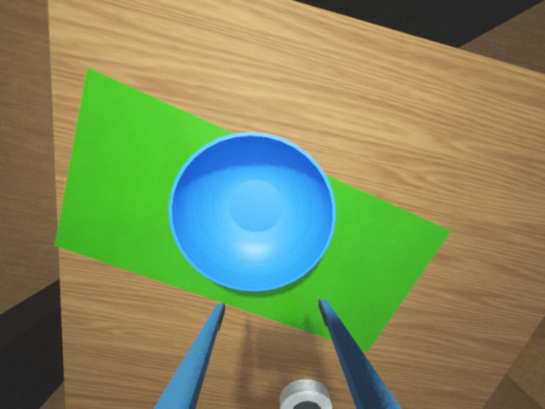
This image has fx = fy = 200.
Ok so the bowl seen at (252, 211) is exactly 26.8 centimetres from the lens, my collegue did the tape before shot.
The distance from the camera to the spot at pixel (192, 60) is 22.7 centimetres.
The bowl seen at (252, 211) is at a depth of 26.8 centimetres.
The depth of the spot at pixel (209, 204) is 25.5 centimetres.
